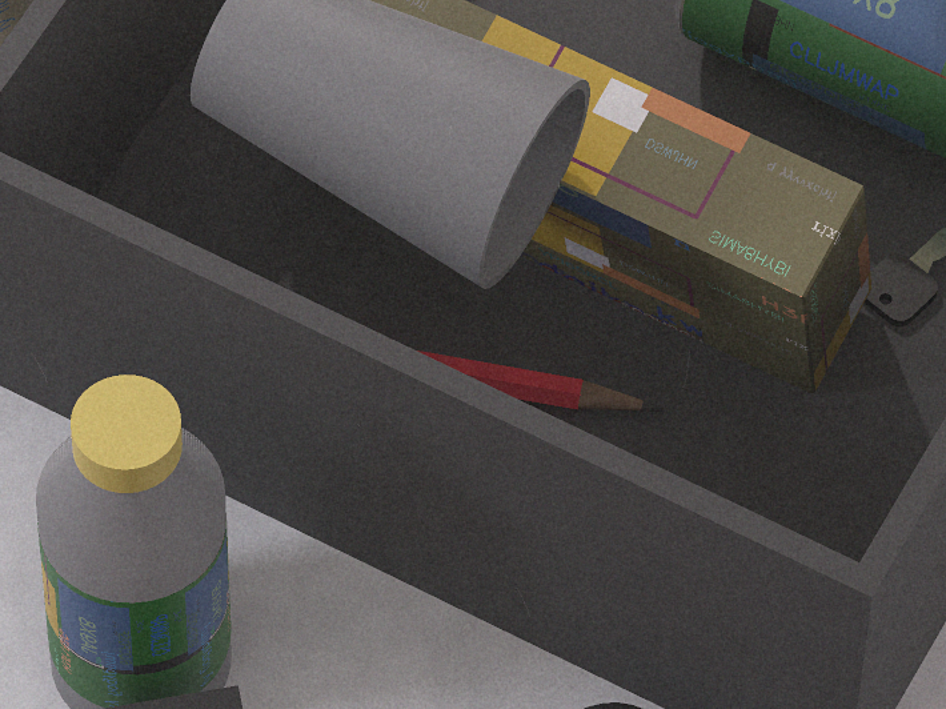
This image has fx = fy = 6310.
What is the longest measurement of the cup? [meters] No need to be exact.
0.1 m
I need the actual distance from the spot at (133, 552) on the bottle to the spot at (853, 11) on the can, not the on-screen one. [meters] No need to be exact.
0.3 m
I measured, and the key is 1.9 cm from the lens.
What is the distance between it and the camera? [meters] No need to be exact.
1.9 cm can't be right. It looks like about 1.9 m.
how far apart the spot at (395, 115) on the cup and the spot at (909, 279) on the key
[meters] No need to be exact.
0.2 m
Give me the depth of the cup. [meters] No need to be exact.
1.8 m
